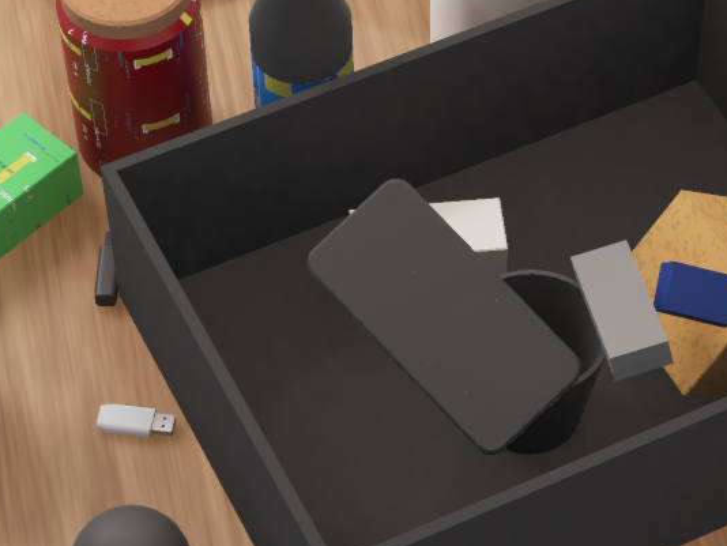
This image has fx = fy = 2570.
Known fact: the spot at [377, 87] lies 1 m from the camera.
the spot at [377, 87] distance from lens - 1 m
